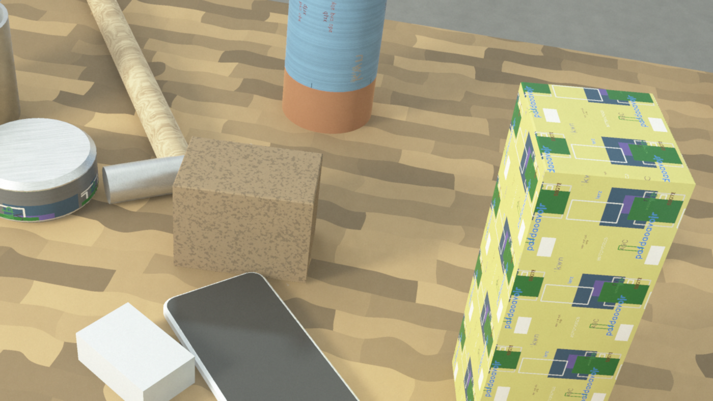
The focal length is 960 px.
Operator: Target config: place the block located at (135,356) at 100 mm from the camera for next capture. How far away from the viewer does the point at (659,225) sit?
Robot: about 431 mm
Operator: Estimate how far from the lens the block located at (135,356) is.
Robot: about 542 mm
